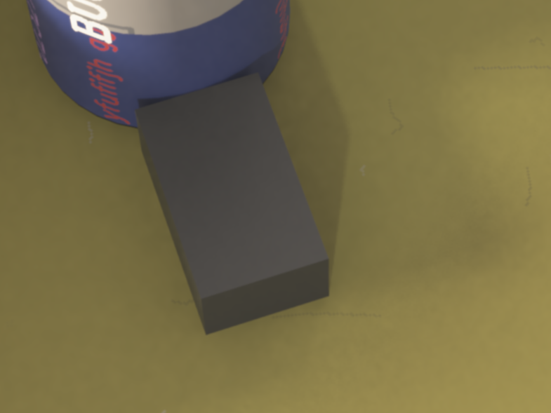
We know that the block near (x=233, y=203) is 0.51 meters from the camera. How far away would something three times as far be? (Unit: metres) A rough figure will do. 1.53 meters
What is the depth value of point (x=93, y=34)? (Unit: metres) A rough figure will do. 0.5 meters
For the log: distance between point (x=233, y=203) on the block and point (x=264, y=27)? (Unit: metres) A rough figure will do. 0.04 meters
